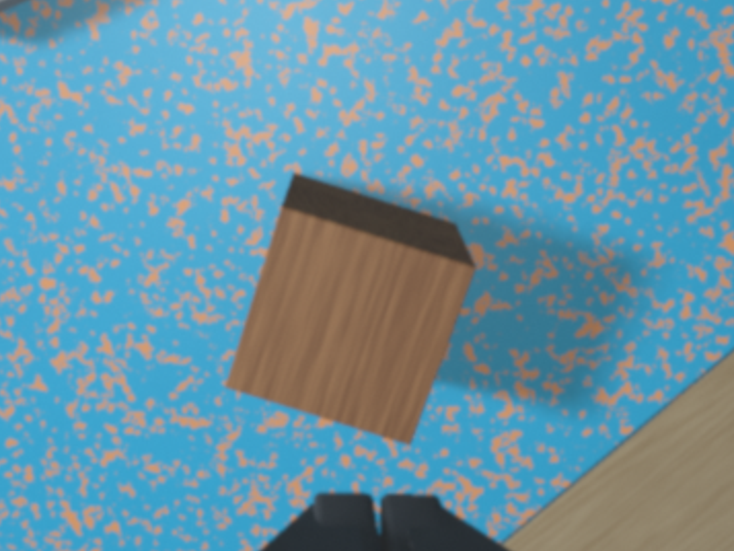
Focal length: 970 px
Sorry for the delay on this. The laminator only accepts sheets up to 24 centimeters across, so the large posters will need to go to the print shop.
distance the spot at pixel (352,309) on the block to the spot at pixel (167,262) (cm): 6.2
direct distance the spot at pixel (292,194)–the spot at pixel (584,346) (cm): 8.6
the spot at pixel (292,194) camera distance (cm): 20.9
